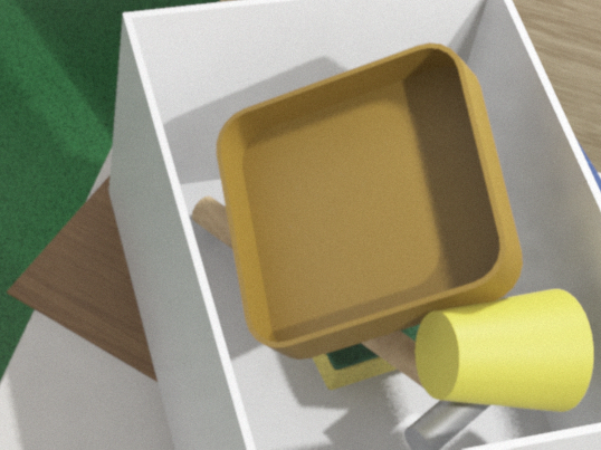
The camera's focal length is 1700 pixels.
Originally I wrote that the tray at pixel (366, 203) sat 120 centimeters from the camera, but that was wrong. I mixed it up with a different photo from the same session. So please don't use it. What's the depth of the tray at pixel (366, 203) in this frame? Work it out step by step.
Real size ≈ 20.5 cm
Edge pixels: (232, 242), (498, 160)
Size in the image = sqrt((498 - 232)^2 + (242 - 160)^2) = 278 px
Depth = focal length * real size / size in the image = 1700 * 20.5 / 278 = 125.4 cm
